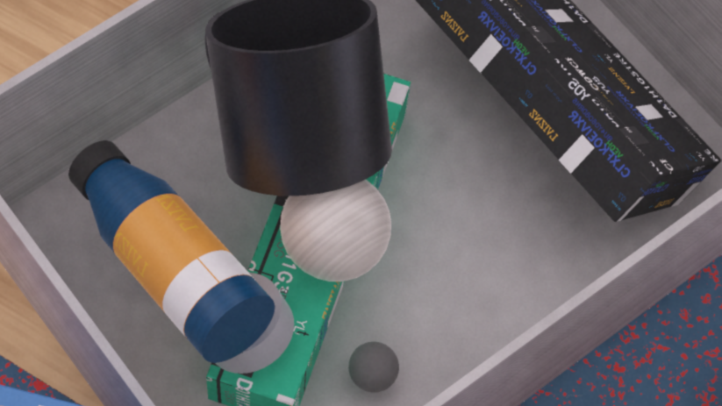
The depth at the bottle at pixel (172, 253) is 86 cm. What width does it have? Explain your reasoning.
Depth = 86.0 cm (given)
Edge pixels: (134, 276), (199, 219)
Size in pixels = √((199 - 134)² + (276 - 219)²) = 86 px
Focal length ≈ 1740 px
Physical size = depth × size in pixels / focal length = 86.0 × 86 / 1740 = 4.3 cm
